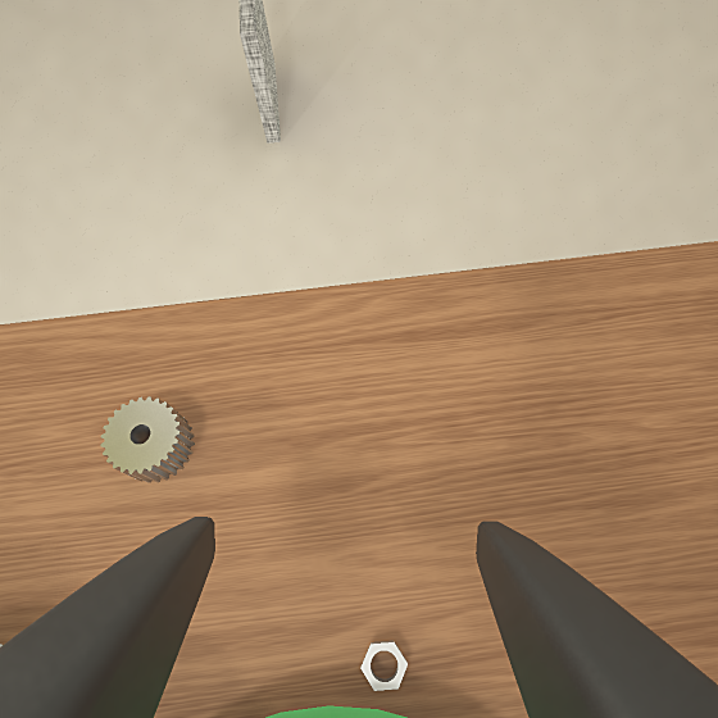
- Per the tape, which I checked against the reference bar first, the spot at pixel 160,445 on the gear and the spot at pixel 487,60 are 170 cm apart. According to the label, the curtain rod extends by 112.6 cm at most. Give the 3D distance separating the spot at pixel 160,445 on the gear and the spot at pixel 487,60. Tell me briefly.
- 170 cm, as you mentioned.
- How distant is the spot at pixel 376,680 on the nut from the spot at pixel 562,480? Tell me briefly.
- Straight line: 11.8 cm.
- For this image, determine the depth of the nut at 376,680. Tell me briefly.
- That's 21.2 cm.
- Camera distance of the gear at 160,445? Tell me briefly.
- The depth is 24 cm.
